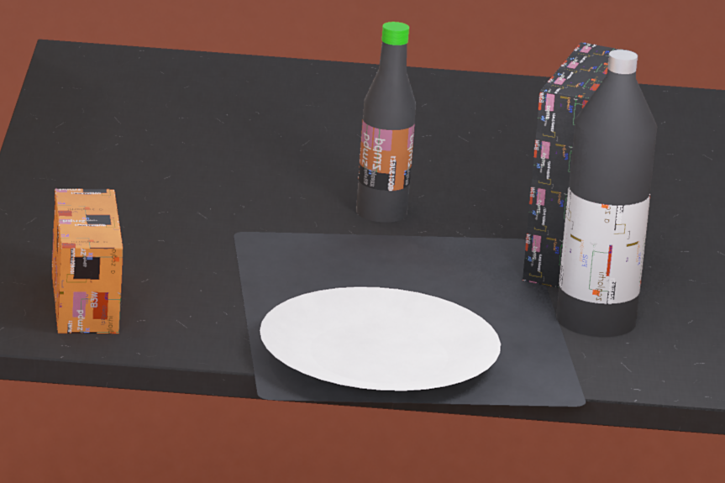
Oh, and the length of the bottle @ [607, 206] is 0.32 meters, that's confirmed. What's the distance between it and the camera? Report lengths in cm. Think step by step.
Actual size: about 32.0 cm (your figure)
Endpoints: (595, 336), (623, 50)
Apparent size = sqrt((623 - 595)^2 + (336 - 50)^2) = 287 px
Focal length: about 3510 px
Distance = focal length * actual size / apparent size = 3510 * 32.0 / 287 = 391.4 cm
